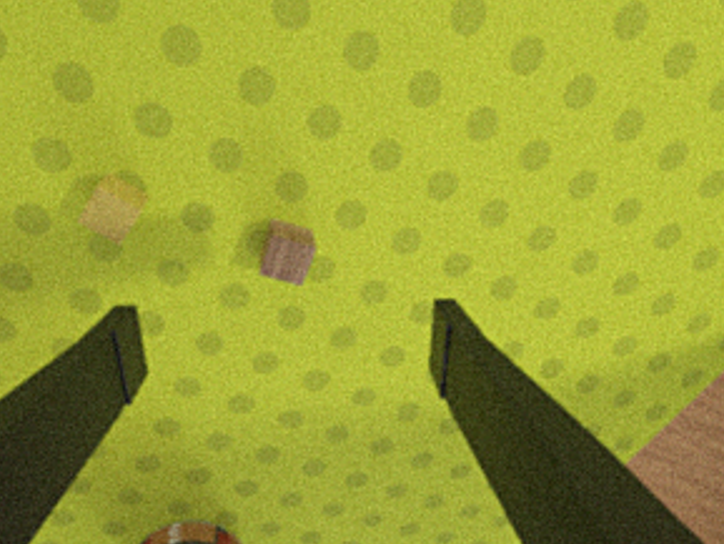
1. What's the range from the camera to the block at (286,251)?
about 224 mm
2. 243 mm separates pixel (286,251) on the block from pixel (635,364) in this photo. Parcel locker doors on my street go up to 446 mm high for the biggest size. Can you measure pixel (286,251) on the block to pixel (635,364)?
243 mm
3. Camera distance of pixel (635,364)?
about 331 mm
